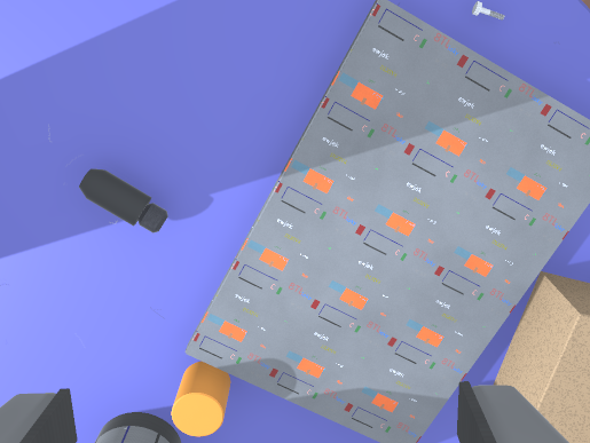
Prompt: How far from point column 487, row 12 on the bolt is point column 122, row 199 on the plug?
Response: Measured in 3D, the distance from point column 122, row 199 on the plug to point column 487, row 12 on the bolt is 23.2 cm.

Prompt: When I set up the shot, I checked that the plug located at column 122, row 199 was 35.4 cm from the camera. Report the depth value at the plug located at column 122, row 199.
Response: The camera is separated from the plug located at column 122, row 199 by 35.4 cm.

